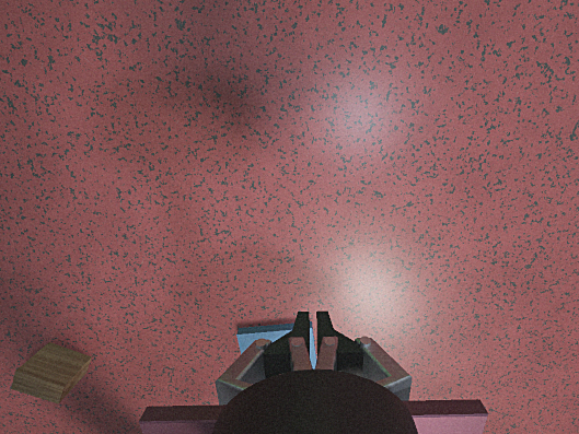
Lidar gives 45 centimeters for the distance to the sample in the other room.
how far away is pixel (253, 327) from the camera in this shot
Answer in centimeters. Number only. 29
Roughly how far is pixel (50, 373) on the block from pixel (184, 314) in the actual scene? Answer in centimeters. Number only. 13.3
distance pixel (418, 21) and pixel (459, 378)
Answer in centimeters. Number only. 34.8
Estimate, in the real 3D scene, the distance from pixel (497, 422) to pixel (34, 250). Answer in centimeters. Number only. 52.7
